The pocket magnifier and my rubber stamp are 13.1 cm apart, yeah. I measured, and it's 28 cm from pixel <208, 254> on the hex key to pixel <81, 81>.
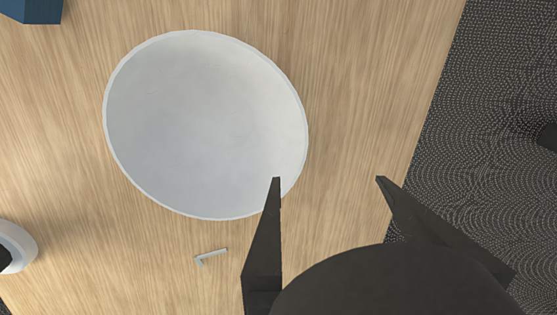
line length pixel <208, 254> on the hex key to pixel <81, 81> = 28 cm.
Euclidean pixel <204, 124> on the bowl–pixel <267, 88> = 8.9 cm.
